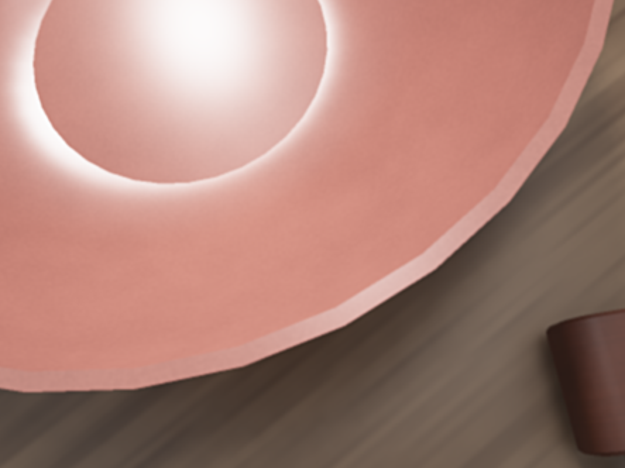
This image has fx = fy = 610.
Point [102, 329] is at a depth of 0.11 m.
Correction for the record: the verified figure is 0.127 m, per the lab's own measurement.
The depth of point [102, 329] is 0.127 m.
